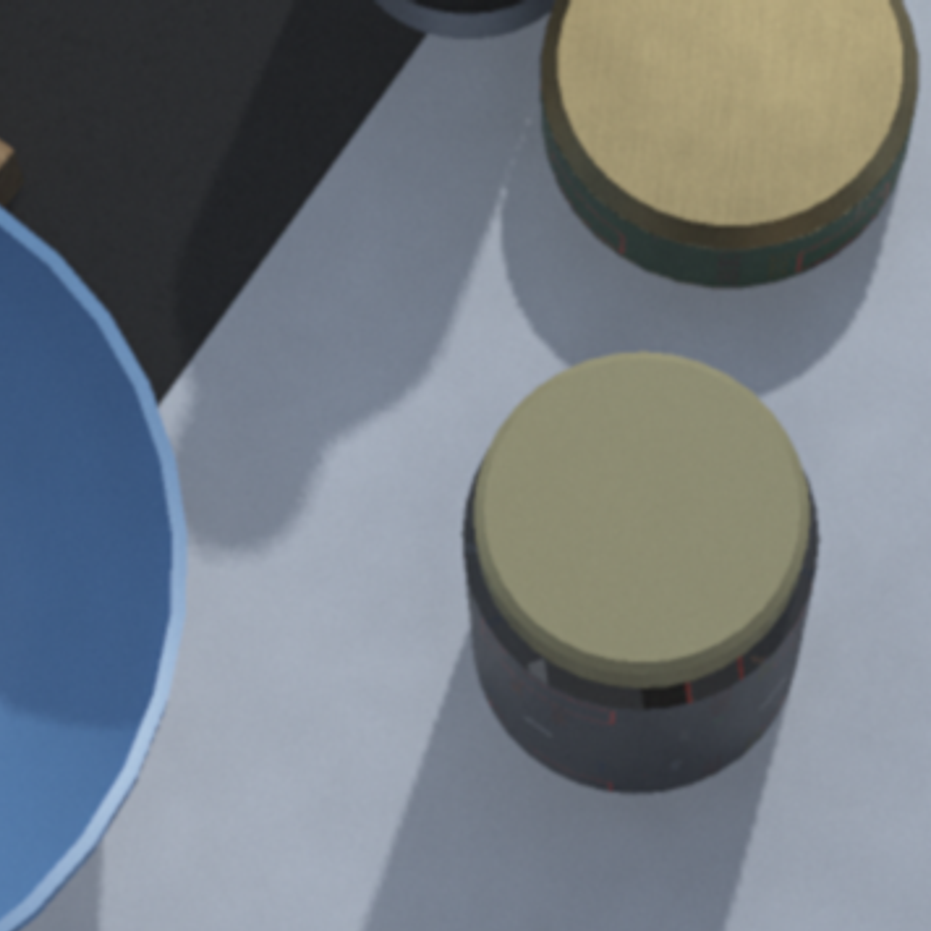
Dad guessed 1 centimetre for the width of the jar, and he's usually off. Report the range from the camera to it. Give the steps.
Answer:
Physical size ≈ 7.1 cm
Opposite edges: (466, 574), (814, 574)
Size in pixels = 814 - 466 = 348 px
Focal length ≈ 4200 px
Distance from the camera = focal length × physical size / size in pixels = 4200 × 7.1 / 348 = 85.7 cm
